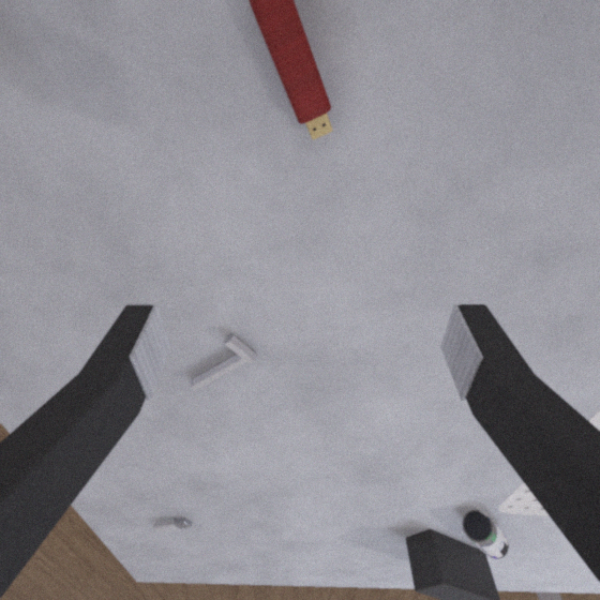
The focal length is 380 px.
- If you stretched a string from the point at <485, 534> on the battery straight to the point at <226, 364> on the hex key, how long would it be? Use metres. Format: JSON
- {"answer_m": 0.286}
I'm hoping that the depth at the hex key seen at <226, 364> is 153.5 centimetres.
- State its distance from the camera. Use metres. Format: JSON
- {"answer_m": 0.216}
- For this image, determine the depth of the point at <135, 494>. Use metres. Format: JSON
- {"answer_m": 0.337}
